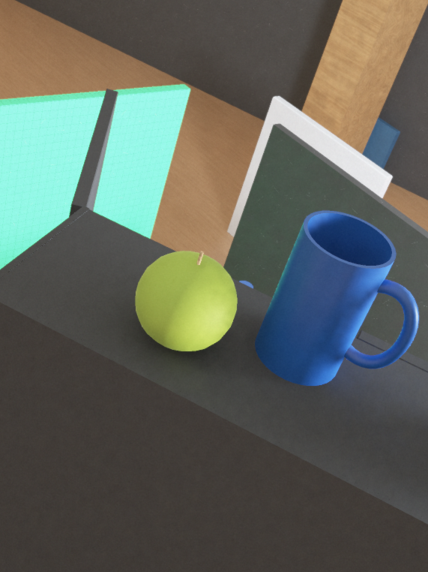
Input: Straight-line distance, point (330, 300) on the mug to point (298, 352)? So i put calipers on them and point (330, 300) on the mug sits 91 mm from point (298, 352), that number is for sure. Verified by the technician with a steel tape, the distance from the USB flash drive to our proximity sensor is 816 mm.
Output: It's 91 mm, as stated.
